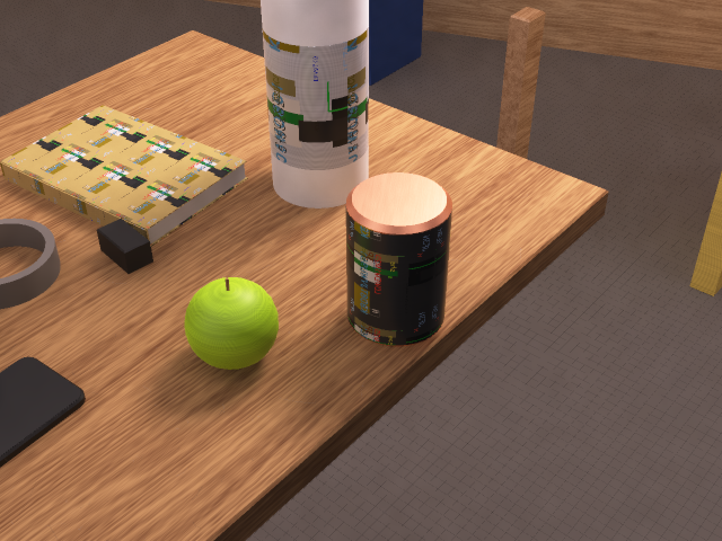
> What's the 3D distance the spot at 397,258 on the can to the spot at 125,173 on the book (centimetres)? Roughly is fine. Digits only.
33
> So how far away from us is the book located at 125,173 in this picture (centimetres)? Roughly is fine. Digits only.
86
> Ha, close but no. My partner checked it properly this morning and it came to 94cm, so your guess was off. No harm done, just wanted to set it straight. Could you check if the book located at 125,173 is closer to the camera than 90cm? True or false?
False
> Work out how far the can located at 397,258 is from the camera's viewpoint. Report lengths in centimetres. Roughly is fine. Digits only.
71
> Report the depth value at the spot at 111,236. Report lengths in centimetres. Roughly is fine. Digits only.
85
